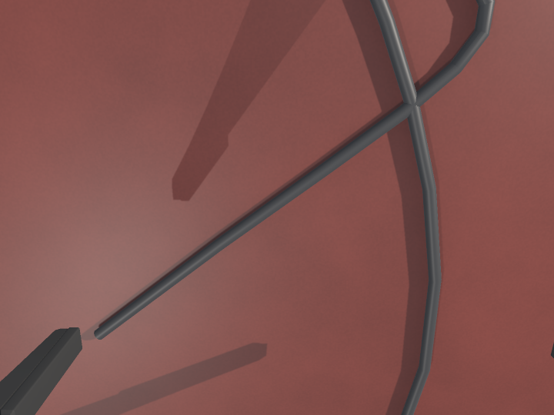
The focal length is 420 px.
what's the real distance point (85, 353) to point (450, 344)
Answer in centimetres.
13
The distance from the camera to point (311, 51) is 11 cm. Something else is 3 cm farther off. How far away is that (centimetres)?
14
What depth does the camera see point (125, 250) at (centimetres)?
13
